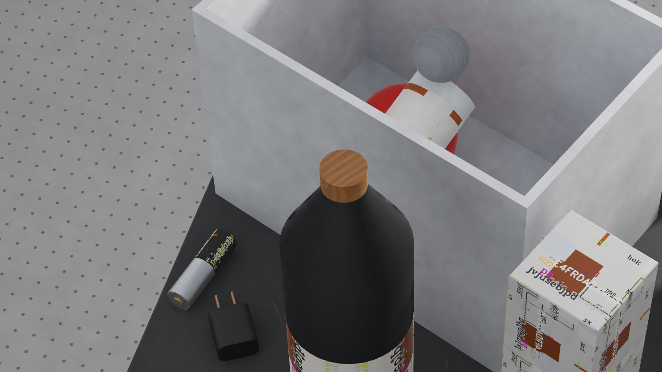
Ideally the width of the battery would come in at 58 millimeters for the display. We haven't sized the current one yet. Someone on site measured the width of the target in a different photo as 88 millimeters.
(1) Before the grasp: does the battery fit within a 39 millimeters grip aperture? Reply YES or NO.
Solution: YES.
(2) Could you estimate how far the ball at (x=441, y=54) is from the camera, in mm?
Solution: Around 1401 millimeters.
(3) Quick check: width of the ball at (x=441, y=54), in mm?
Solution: Around 41 millimeters.
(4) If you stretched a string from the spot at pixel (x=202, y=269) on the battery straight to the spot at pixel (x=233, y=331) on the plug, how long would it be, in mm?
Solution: Around 66 millimeters.
